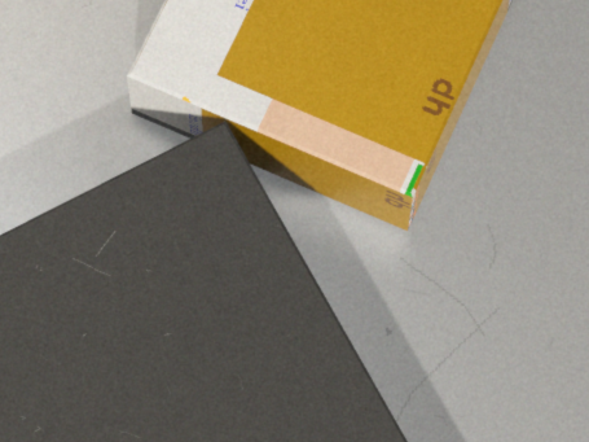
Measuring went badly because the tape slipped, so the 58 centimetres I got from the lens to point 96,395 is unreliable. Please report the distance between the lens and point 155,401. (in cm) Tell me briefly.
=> Along the camera's viewing axis, point 155,401 is 66.6 cm out.
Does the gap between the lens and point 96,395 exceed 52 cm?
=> Yes
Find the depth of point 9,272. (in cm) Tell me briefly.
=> Along the camera's viewing axis, point 9,272 is 67.5 cm out.
